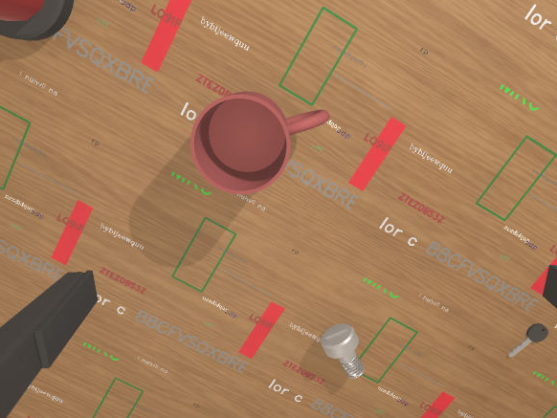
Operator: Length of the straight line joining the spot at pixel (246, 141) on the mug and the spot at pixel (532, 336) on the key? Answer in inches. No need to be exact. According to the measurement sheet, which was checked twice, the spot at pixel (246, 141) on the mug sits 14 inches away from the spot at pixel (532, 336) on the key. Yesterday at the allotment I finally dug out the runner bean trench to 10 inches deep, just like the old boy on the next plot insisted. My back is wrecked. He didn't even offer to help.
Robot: 14
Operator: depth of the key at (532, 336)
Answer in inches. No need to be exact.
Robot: 18
